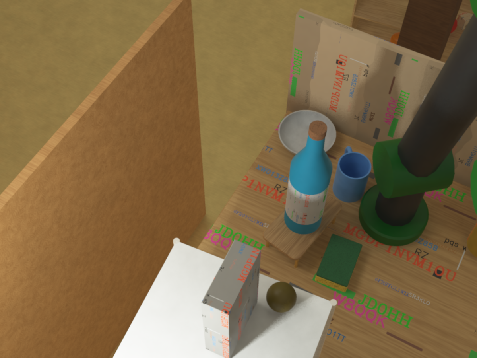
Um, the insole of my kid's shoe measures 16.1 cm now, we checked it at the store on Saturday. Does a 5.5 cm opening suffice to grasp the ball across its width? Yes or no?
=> yes
